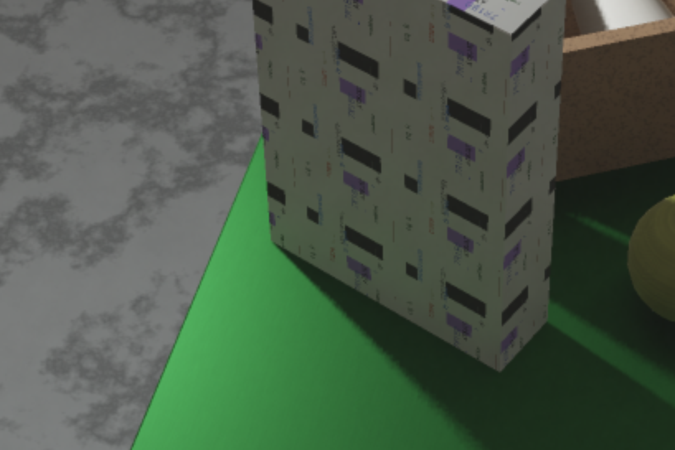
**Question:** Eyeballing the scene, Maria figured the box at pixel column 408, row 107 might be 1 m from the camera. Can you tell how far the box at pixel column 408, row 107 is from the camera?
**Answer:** Around 1.27 m

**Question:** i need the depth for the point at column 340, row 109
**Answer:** Around 1.31 m

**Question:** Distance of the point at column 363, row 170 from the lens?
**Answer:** Around 1.34 m

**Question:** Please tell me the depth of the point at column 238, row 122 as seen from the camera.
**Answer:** Around 2.84 m

